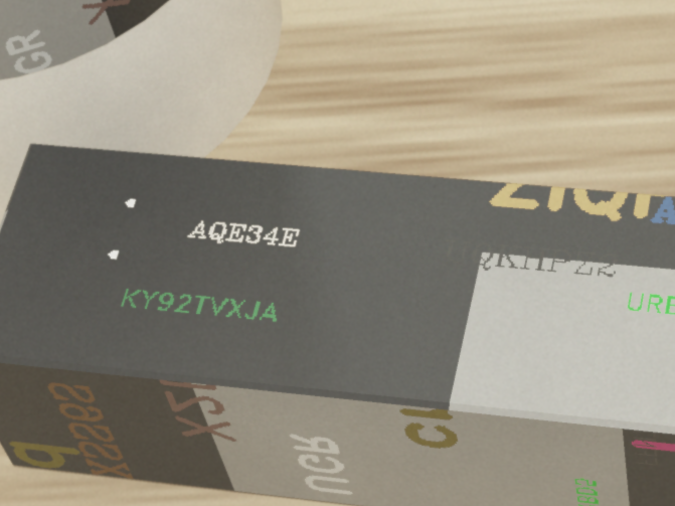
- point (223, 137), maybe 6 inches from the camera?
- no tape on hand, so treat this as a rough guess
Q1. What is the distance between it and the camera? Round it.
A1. 15 inches.

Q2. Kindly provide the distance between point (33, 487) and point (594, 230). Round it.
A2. 4 inches.

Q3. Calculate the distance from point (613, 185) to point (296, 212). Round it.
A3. 3 inches.

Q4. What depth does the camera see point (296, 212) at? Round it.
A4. 13 inches.

